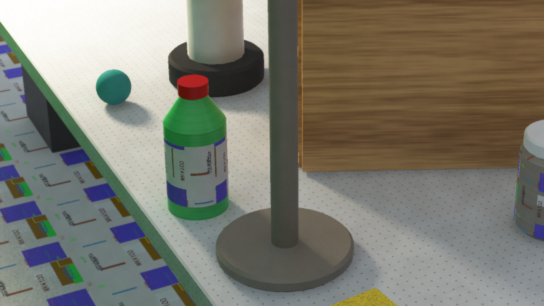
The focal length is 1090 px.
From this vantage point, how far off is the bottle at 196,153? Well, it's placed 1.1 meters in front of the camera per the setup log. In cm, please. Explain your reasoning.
Distance from the camera = 110.0 cm, as given
There's nothing to calculate: the depth is 110.0 cm.
